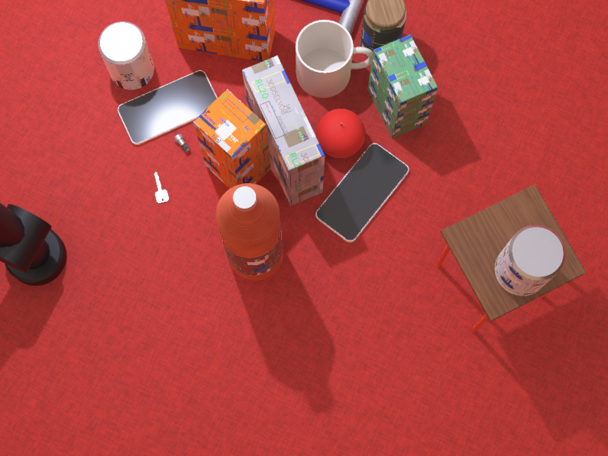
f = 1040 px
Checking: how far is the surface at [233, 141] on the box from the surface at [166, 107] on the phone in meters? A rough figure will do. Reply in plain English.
Close to 0.3 meters.
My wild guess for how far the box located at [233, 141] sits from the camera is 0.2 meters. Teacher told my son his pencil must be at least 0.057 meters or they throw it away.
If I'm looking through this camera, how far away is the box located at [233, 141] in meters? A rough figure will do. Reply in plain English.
The camera is 1.5 meters from the box located at [233, 141].
